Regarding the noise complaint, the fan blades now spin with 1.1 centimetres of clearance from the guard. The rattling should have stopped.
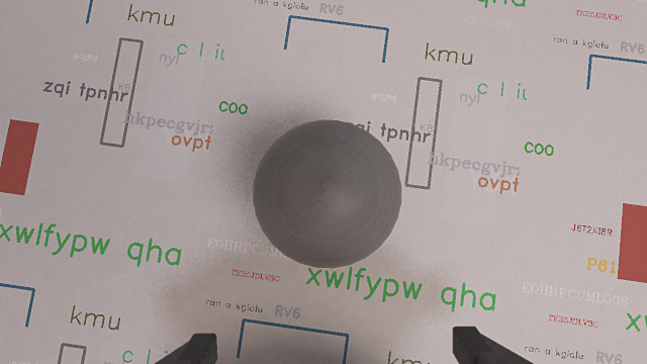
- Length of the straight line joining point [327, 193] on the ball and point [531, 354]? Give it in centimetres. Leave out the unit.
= 14.1
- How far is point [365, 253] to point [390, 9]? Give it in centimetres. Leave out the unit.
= 13.7
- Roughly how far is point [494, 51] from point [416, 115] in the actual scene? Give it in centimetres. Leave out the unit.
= 5.5
